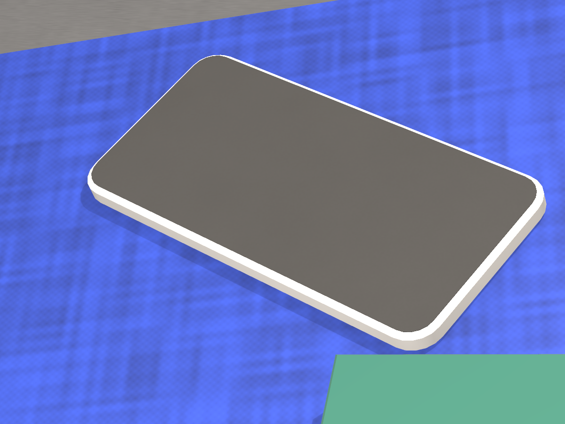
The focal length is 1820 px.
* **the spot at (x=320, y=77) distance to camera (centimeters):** 65
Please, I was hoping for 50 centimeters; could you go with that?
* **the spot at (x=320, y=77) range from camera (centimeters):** 65
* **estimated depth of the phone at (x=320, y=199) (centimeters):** 60
